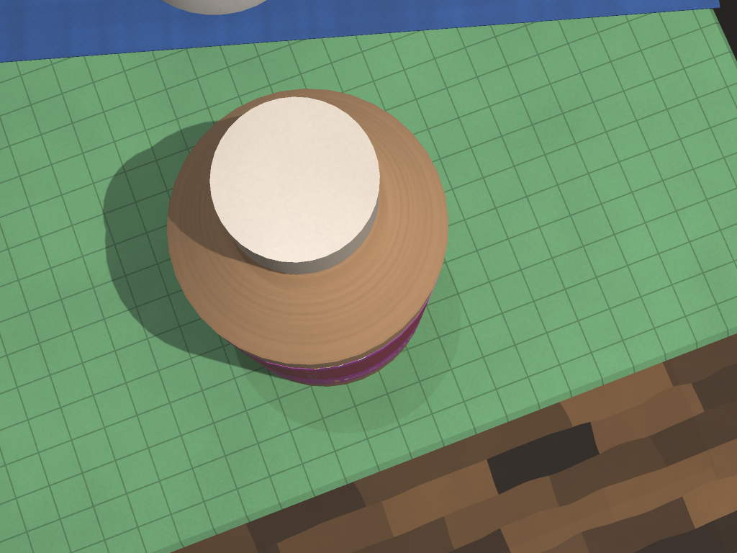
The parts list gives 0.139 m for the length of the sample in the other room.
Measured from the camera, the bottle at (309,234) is 0.182 m away.
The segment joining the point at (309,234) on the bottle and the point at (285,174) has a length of 0.012 m.
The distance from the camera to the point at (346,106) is 0.218 m.
